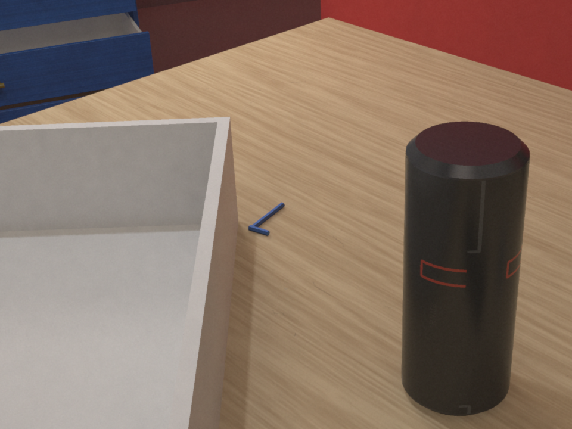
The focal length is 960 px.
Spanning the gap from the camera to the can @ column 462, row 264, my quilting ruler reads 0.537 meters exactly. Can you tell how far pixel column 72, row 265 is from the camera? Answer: 0.766 meters
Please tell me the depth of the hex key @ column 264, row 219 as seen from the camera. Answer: 0.818 meters
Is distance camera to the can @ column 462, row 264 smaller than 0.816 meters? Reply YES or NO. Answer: YES
